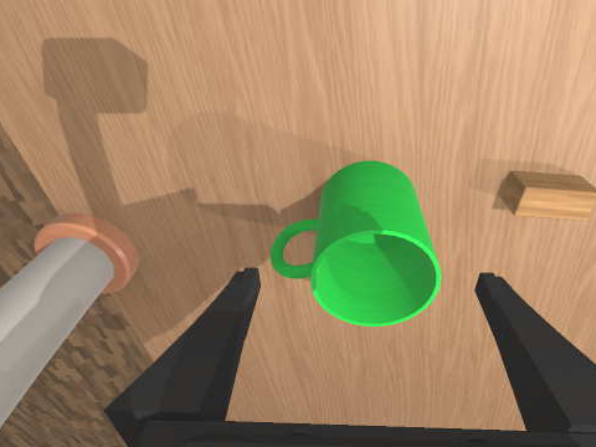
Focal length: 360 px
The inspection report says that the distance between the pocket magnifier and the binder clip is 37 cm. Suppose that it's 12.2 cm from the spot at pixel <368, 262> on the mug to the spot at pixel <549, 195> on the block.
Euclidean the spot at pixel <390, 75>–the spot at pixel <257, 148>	9.5 cm.
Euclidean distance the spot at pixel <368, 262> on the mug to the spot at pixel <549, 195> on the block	12.2 cm.
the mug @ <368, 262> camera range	24.9 cm.
